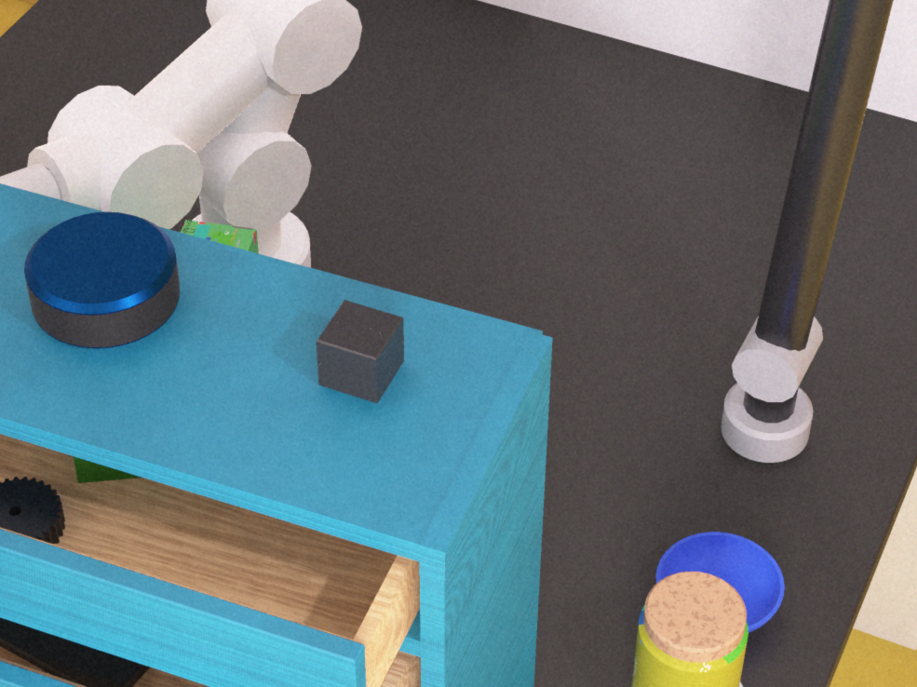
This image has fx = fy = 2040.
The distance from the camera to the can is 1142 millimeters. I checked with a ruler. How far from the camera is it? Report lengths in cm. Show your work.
Distance from the camera ≈ 114.2 cm (from the question)
No estimate is needed, so the answer is 114.2 cm.
